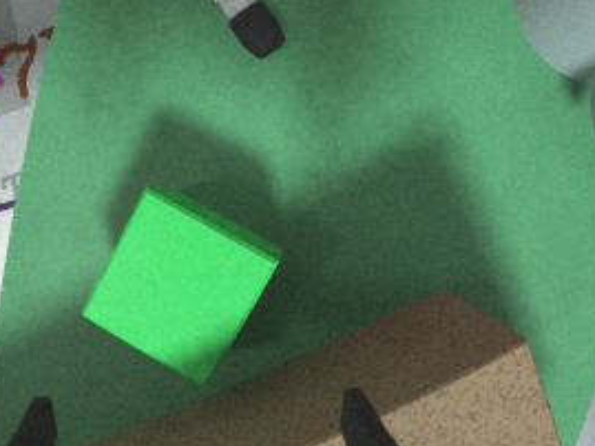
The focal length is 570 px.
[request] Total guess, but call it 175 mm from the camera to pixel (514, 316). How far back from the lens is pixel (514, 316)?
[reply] 219 mm from the camera.
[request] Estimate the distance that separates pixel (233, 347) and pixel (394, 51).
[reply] It's about 132 mm.
